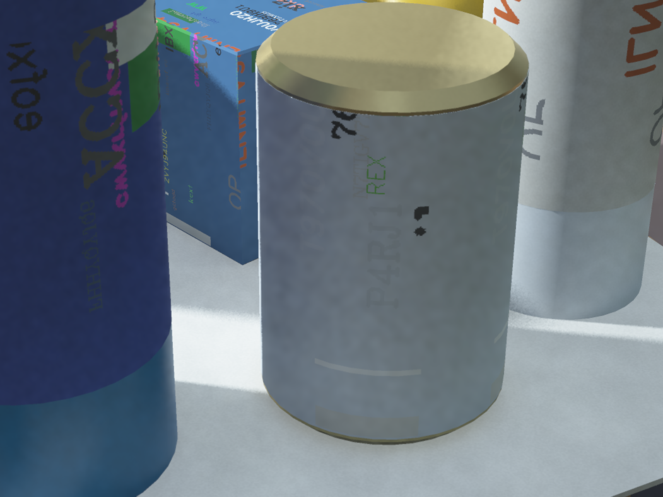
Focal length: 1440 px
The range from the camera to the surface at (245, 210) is 0.494 meters.
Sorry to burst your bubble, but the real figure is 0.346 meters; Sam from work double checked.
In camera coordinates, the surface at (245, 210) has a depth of 0.346 meters.
